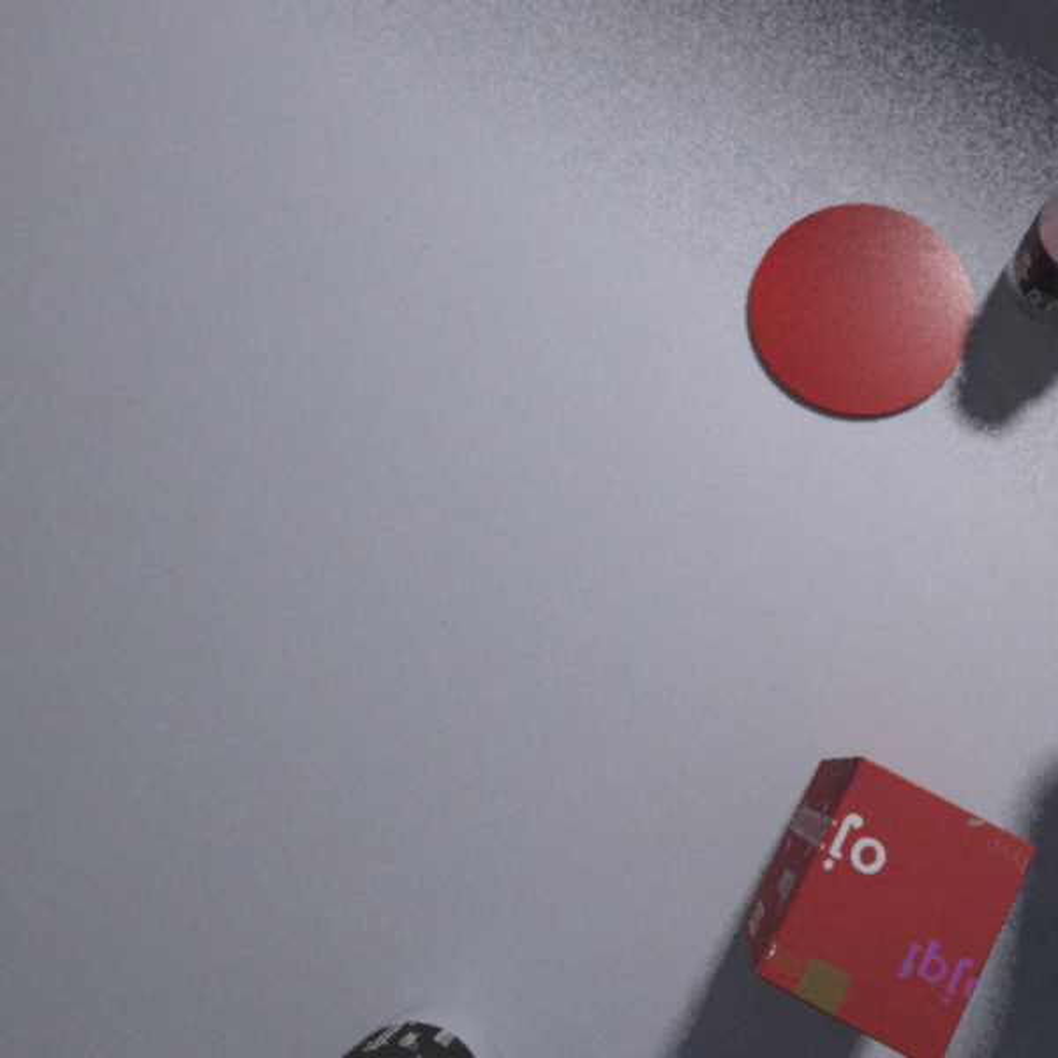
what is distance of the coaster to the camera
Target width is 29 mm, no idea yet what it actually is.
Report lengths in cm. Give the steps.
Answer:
Actual span ≈ 10.0 cm
Edges: (763, 261), (958, 359)
Span in the image = √((958 − 763)² + (359 − 261)²) = 218 px
Focal length ≈ 1240 px
Distance = focal length × actual span / span in the image = 1240 × 10.0 / 218 = 56.9 cm
